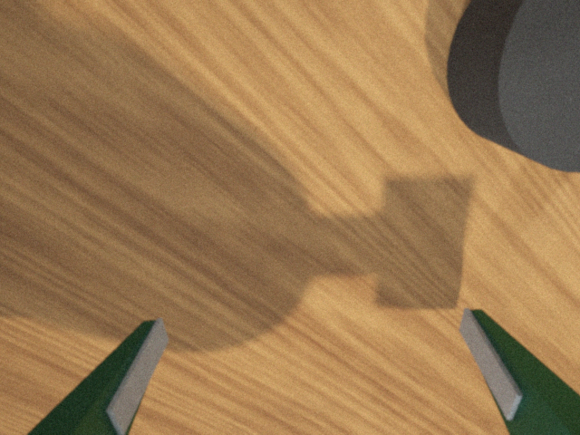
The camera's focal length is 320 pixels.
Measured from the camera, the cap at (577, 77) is 6 centimeters away.
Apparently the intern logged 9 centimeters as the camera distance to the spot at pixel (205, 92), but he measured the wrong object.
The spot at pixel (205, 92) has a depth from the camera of 10 centimeters.
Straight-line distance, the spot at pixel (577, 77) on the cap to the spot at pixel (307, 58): 6 centimeters.
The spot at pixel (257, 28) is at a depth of 9 centimeters.
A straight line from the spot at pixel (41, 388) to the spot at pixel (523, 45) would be 22 centimeters long.
